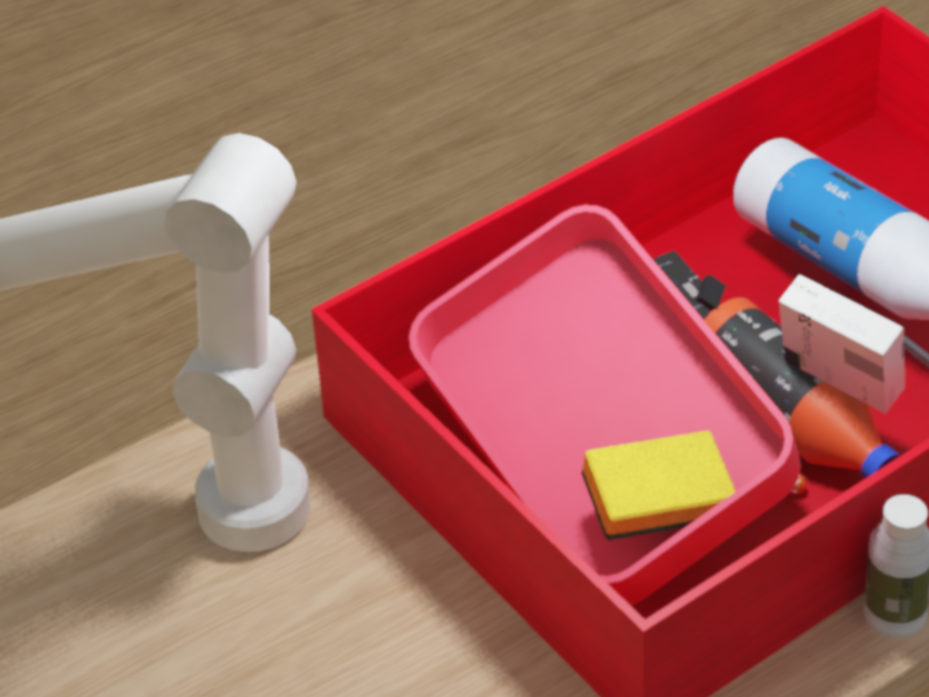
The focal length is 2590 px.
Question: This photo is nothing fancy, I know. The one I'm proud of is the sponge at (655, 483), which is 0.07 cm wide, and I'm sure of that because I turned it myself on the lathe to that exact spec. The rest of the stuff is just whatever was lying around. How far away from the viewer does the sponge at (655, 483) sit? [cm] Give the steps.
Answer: 0.07 cm can't be right, so I'll go by the picture.
Actual span: about 6.8 cm
Endpoints: (651, 441), (666, 530)
Span in the image = sqrt((666 - 651)^2 + (530 - 441)^2) = 90 px
Distance = focal length * actual span / span in the image = 2590 * 6.8 / 90 = 195.7 cm
